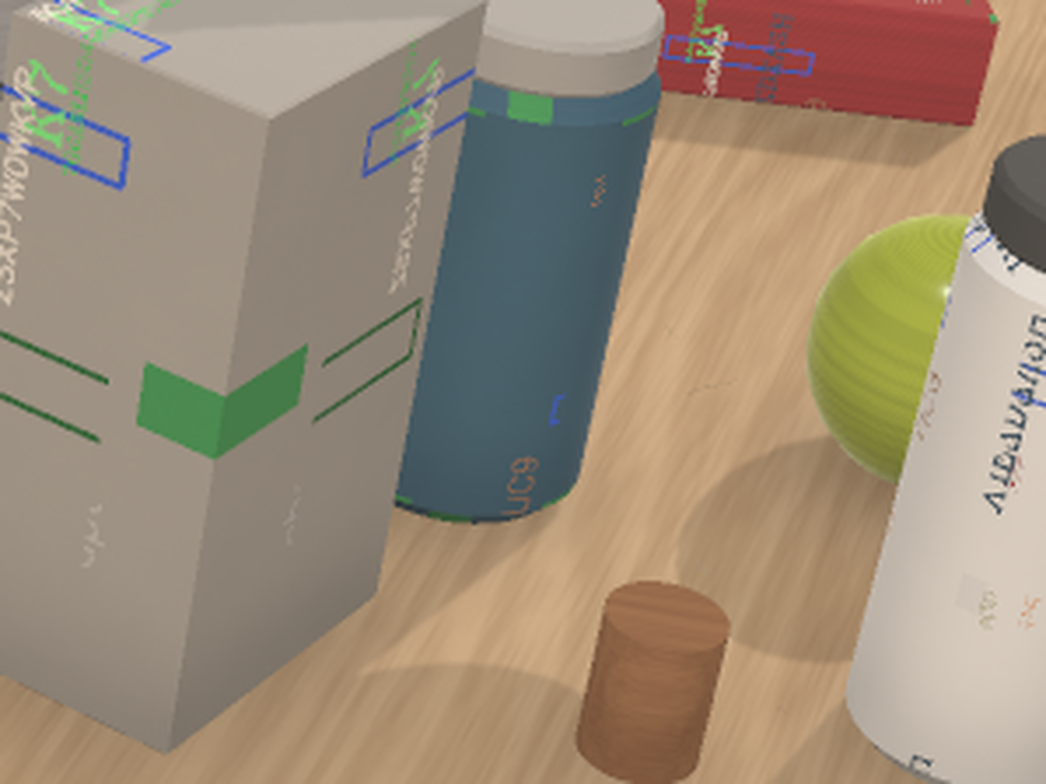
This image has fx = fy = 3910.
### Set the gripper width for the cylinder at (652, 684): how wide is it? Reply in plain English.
Approximately 2.9 cm.

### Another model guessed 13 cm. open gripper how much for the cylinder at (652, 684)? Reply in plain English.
The cylinder at (652, 684): about 2.9 cm.

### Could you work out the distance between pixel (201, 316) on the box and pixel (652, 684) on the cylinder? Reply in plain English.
Around 14.4 cm, point to point.

